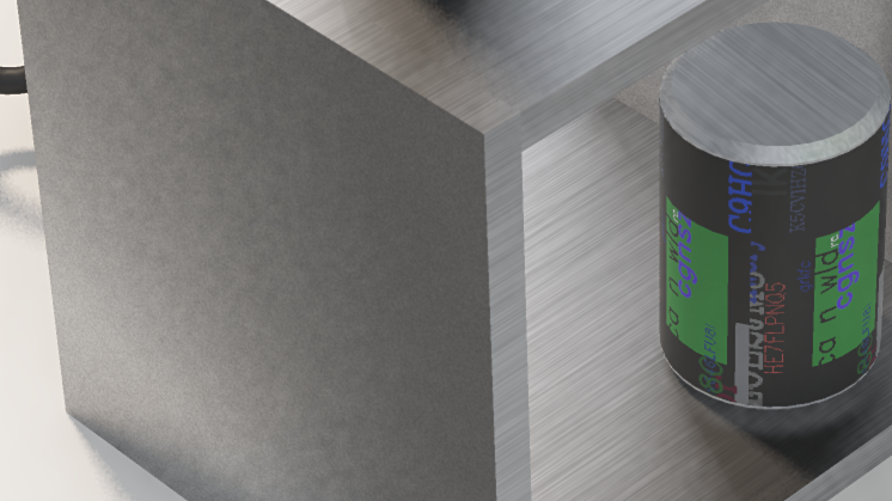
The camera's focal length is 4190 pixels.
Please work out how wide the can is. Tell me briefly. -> Something like 0.07 m.
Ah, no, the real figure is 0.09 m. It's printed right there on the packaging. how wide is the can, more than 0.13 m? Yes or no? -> no
